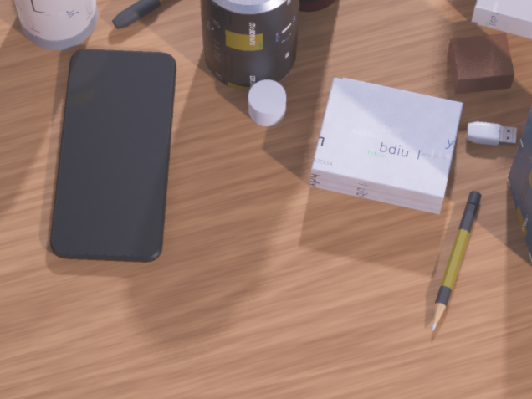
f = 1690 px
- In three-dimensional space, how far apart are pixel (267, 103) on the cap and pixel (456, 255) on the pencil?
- 16.5 centimeters
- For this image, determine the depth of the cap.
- 115.8 centimeters
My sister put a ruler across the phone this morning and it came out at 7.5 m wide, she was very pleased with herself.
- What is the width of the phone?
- 7.5 m can't be right. It looks like about 7.5 centimeters.
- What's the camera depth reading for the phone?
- 115.3 centimeters
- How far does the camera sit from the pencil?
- 112.5 centimeters
